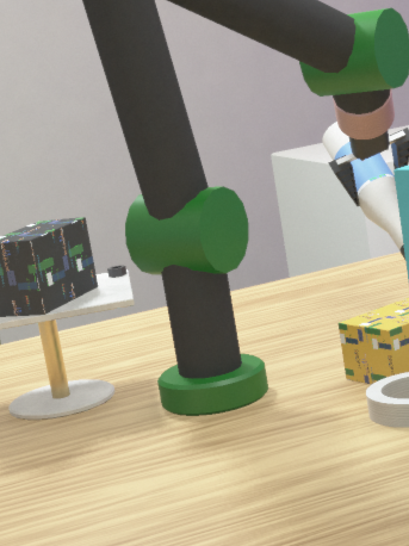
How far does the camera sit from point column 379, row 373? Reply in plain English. Close to 55.5 in.
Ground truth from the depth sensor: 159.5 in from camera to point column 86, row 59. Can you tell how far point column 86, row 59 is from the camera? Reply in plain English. Based on your figure, 159.5 in.
